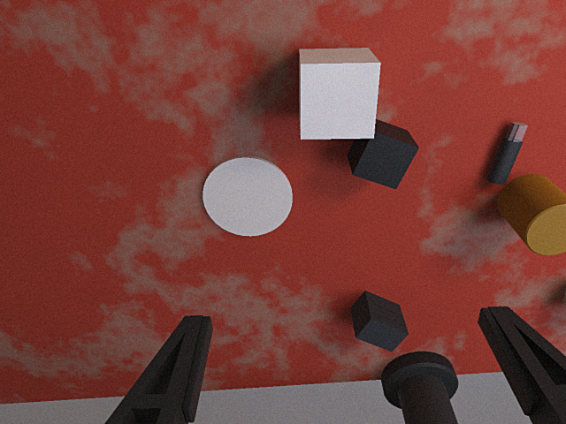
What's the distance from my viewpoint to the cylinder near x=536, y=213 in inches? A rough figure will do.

14 in

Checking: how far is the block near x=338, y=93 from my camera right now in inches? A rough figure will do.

12 in

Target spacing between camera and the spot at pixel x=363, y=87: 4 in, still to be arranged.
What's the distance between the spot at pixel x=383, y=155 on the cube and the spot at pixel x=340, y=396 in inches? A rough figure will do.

69 in

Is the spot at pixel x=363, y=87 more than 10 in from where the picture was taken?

yes

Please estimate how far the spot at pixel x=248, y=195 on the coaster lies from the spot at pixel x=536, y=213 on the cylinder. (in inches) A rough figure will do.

10 in

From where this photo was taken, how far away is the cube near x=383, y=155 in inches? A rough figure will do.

14 in

